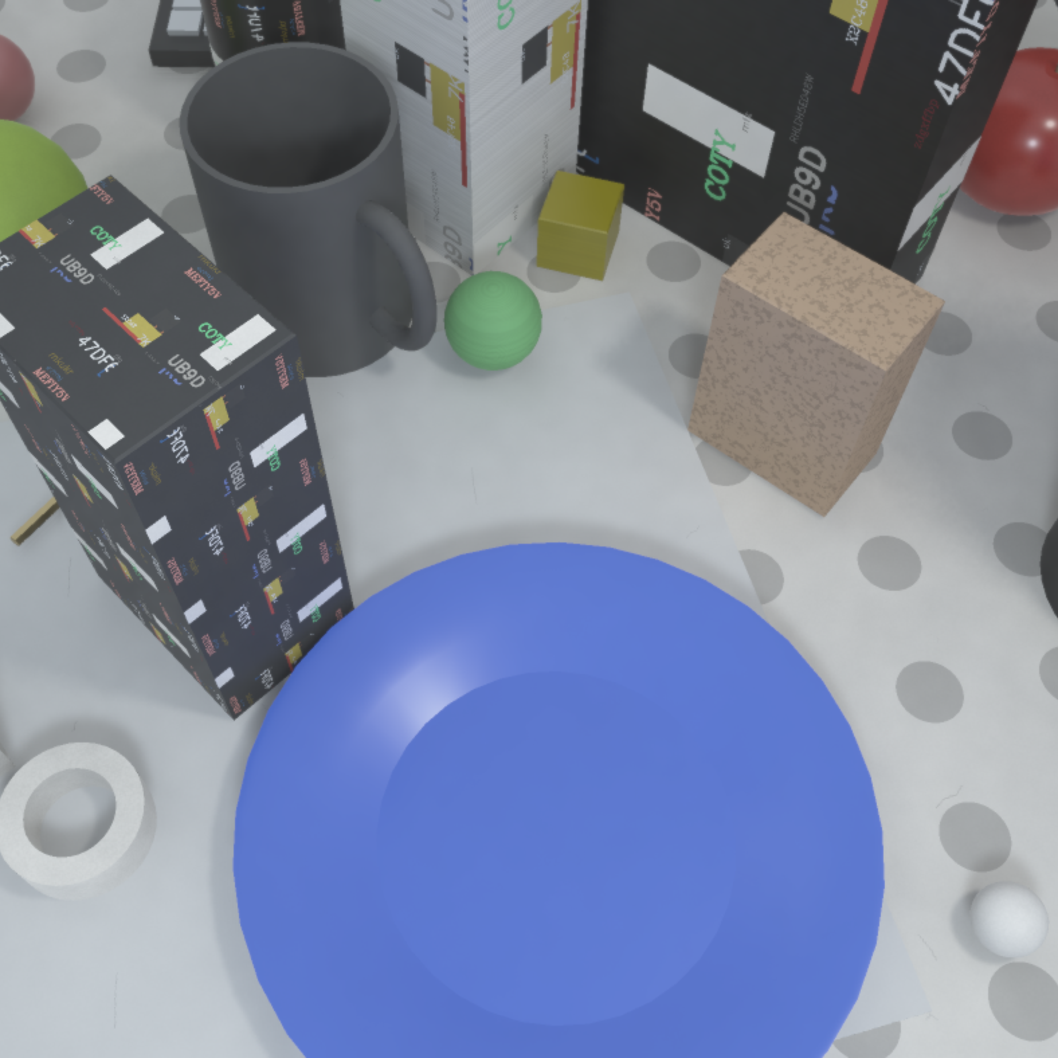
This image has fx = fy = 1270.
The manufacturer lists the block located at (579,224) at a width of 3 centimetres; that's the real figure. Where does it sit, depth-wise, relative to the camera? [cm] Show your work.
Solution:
Physical size ≈ 3.0 cm, as given
Edge pixels: (539, 216), (617, 233)
Apparent size = √((617 - 539)² + (233 - 216)²) = 80 px
Distance = focal length · physical size / apparent size = 1270 · 3.0 / 80 = 47.6 cm
